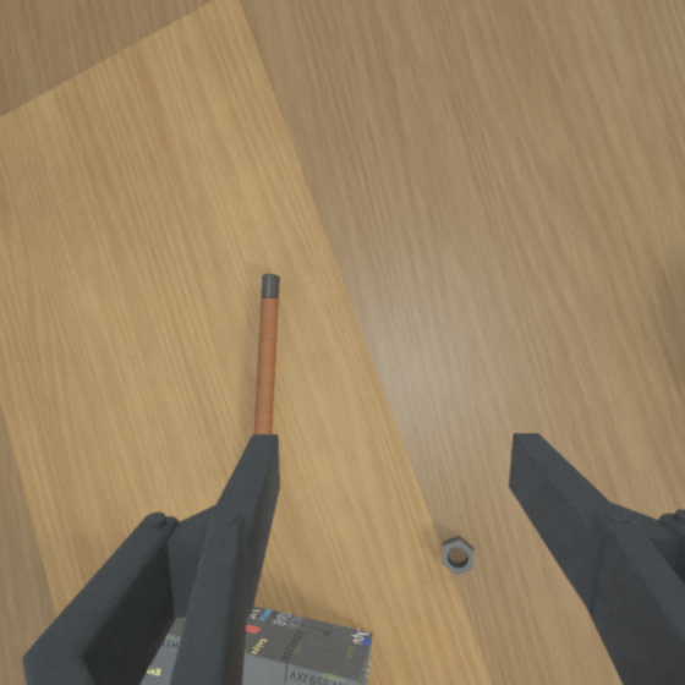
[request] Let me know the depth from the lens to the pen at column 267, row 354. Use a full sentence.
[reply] The depth of the pen at column 267, row 354 is 0.29 m.
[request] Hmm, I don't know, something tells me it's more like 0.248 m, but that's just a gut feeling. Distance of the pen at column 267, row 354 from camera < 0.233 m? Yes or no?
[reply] no
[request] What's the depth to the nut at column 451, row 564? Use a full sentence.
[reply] Along the camera's viewing axis, the nut at column 451, row 564 is 0.266 m out.
